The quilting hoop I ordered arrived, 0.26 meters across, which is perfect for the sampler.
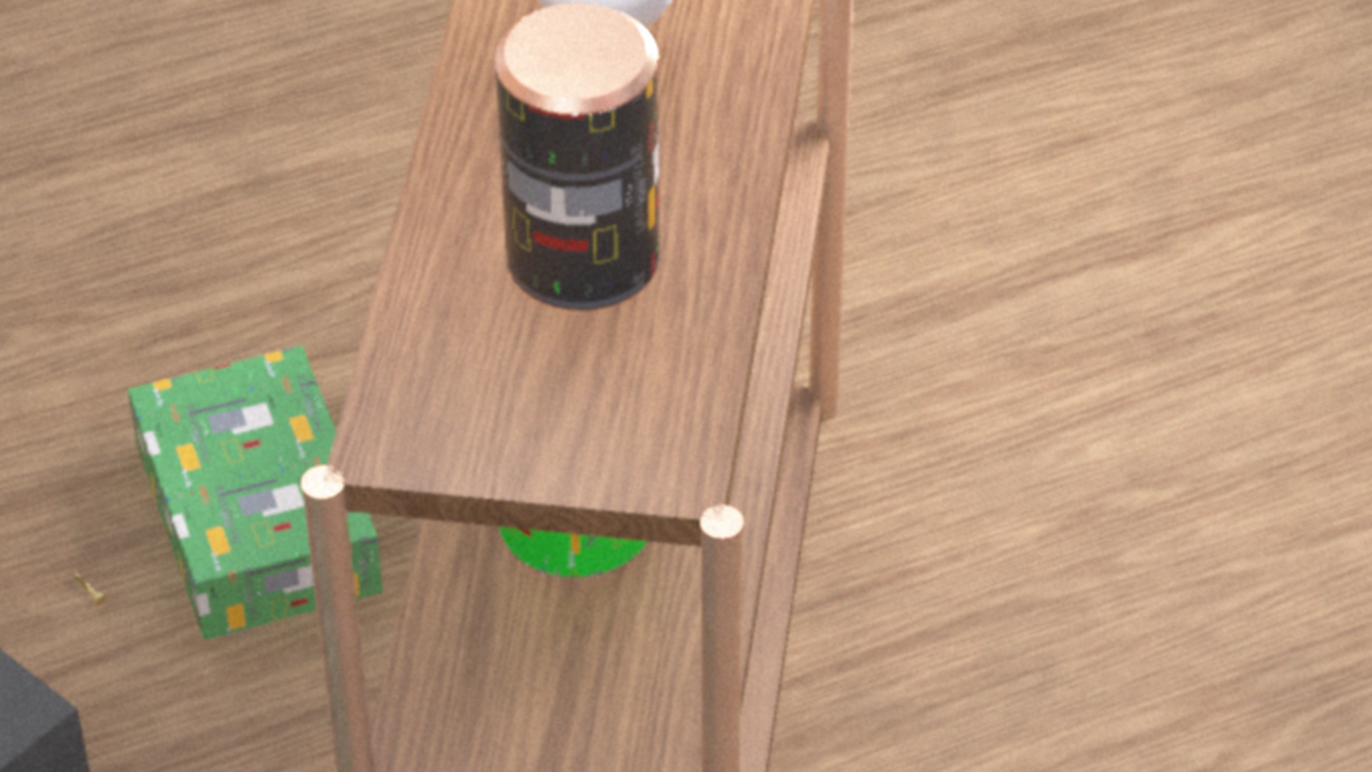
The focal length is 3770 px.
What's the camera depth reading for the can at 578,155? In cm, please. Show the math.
True size ≈ 6.4 cm
Opposite edges: (500, 158), (656, 156)
Apparent size = sqrt((656 - 500)^2 + (158 - 156)^2) = 156 px
Distance from the camera = focal length * true size / apparent size = 3770 * 6.4 / 156 = 154.7 cm
